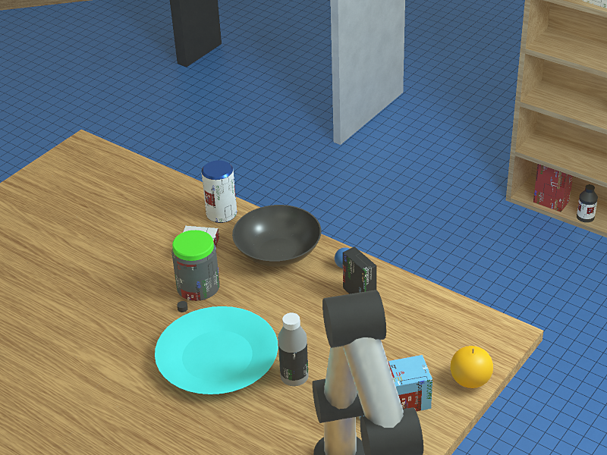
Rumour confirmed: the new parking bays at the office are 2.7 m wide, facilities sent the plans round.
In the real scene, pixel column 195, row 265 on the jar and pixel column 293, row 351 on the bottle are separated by 0.3 m, point to point.
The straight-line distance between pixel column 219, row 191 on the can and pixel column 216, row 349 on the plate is 0.39 m.
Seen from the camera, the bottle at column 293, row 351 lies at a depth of 2 m.
